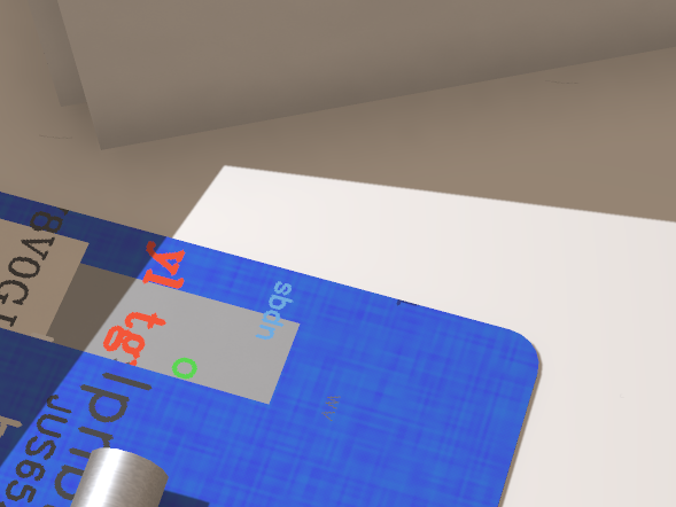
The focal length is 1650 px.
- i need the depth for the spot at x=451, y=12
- approx. 59.3 cm
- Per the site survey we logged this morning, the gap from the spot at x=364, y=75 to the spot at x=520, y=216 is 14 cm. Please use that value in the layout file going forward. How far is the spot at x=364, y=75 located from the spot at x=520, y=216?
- 14 cm
